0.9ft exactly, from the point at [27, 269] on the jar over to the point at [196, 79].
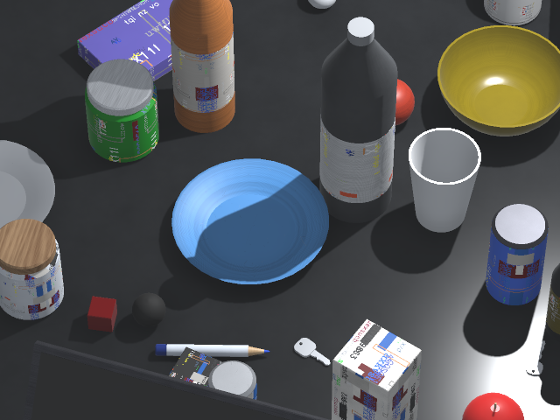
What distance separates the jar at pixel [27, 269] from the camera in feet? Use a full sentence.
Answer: Measured from the camera, the jar at pixel [27, 269] is 8.1ft away.
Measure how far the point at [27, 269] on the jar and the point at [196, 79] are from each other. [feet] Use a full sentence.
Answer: The point at [27, 269] on the jar and the point at [196, 79] are 0.9ft apart.
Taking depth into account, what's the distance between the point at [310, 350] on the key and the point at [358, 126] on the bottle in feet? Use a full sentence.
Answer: The vector from the point at [310, 350] on the key to the point at [358, 126] on the bottle has a length of 0.7ft.
